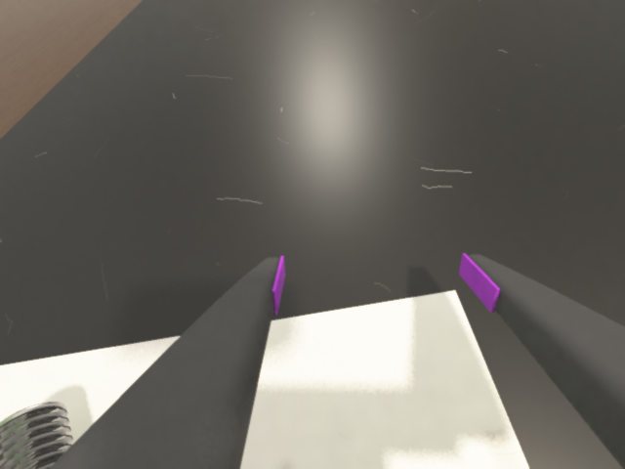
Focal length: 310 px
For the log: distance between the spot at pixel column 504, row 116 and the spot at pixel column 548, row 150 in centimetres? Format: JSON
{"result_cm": 3.6}
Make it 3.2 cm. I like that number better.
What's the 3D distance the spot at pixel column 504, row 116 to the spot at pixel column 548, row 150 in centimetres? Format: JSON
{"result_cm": 3.6}
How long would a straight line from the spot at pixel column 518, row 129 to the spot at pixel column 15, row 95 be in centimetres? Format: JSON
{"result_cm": 267.4}
